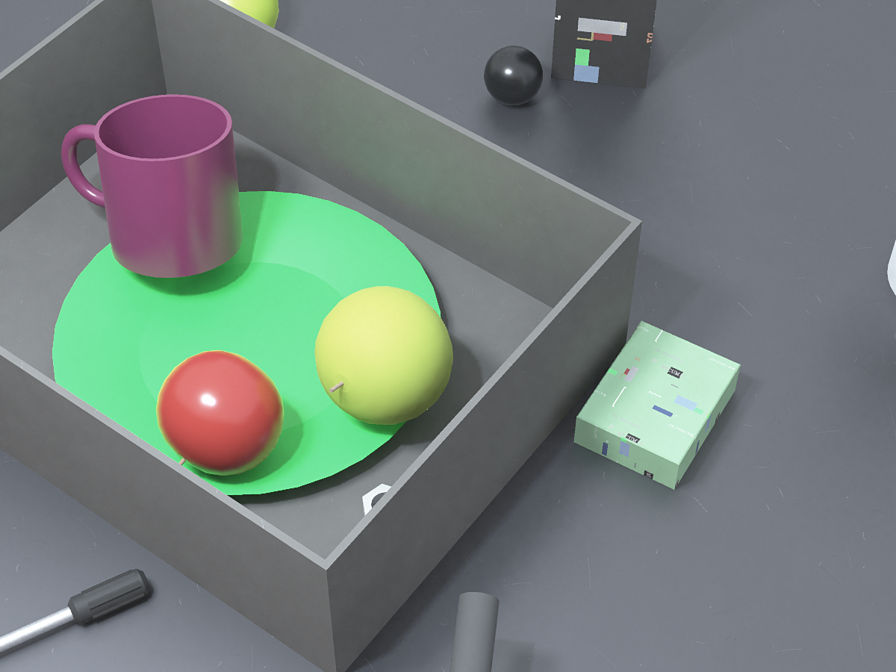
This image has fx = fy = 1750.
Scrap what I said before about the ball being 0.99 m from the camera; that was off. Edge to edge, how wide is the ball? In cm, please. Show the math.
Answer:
Distance from the camera ≈ 125.4 cm
Endpoints: (484, 75), (542, 75)
Size in pixels = 542 - 484 = 58 px
Actual size = distance from the camera * size in pixels / focal length = 125.4 * 58 / 1750 = 4.2 cm
